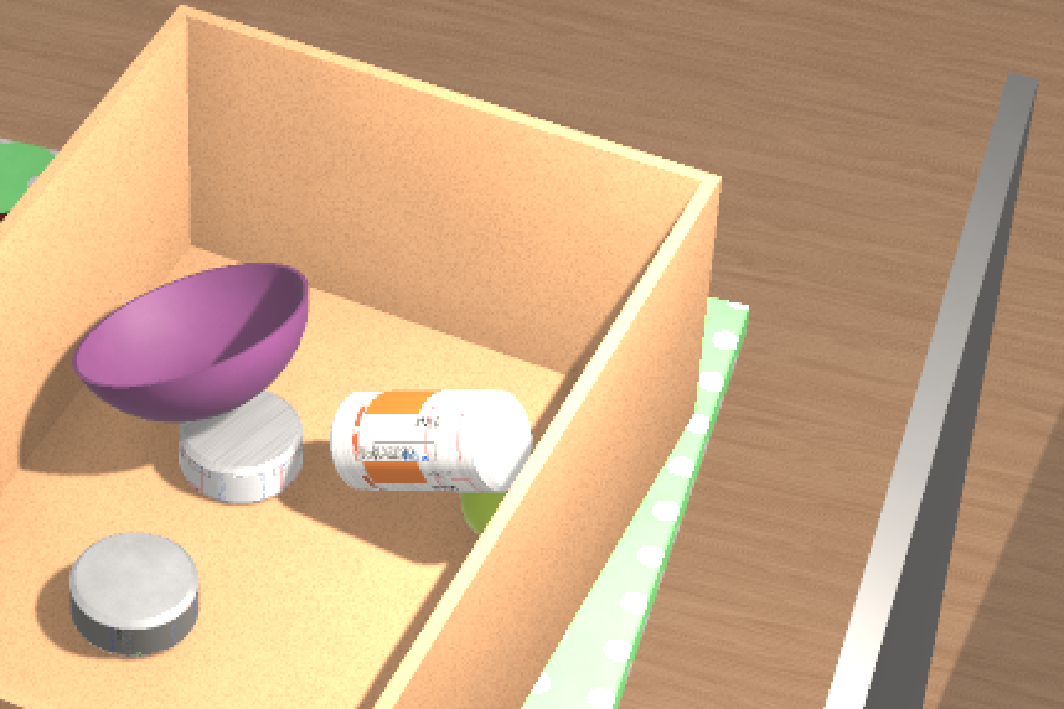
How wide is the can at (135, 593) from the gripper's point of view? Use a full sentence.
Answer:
The can at (135, 593) has a width of 0.3 feet.
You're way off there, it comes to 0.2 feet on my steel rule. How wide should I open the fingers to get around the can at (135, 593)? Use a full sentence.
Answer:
In reality, the can at (135, 593) is 0.2 feet wide.
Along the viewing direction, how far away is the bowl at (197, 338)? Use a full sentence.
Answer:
The distance from the camera to the bowl at (197, 338) is 6.2 feet.
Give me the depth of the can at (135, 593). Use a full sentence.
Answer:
The can at (135, 593) sits 5.8 feet from the camera.
